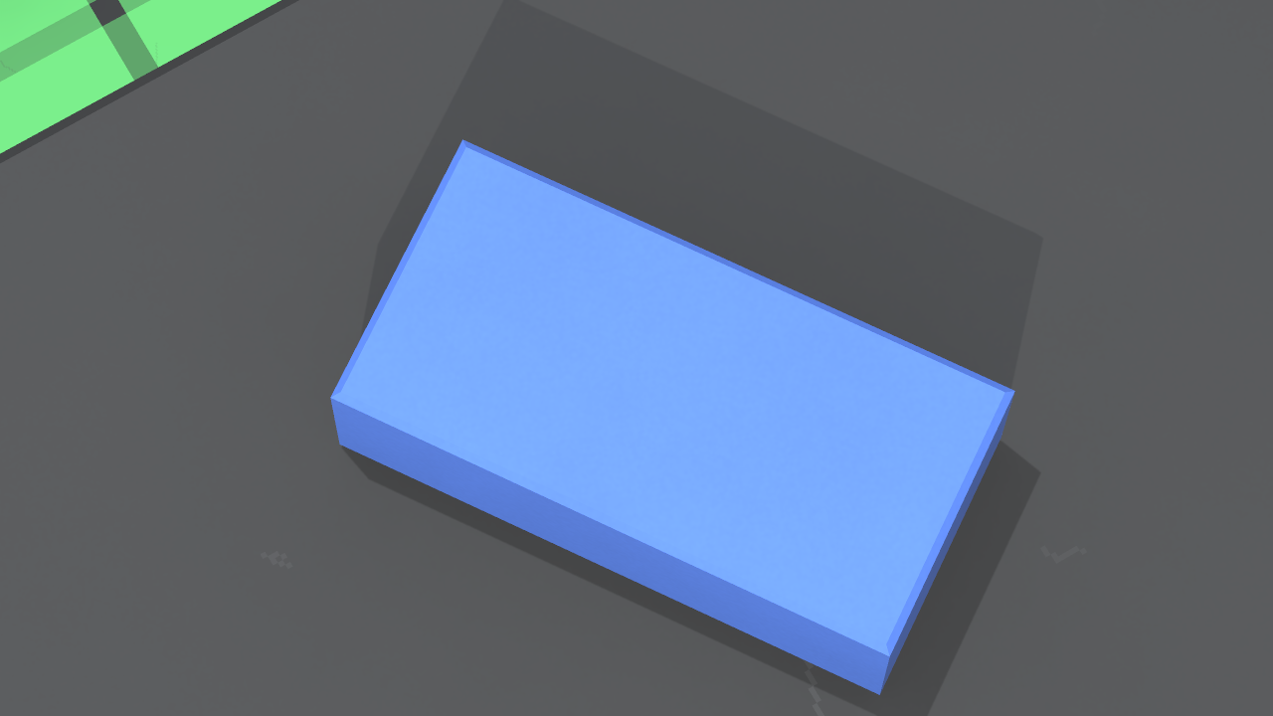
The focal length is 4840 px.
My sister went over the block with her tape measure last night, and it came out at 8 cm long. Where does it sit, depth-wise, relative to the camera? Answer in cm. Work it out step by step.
Actual size: about 8.0 cm (as stated)
Opposite edges: (388, 283), (949, 544)
Size in pixels = sqrt((949 - 388)^2 + (544 - 283)^2) = 619 px
Distance = focal length * actual size / size in pixels = 4840 * 8.0 / 619 = 62.6 cm
